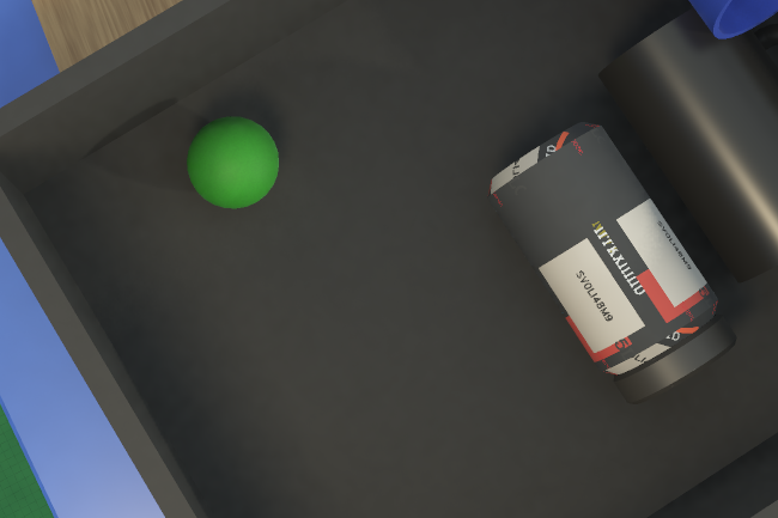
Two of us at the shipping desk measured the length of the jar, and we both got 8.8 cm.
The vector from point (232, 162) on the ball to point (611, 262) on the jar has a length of 12.9 cm.
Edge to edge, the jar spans 4.5 cm.
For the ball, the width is 3.1 cm.
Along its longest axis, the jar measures 8.8 cm.
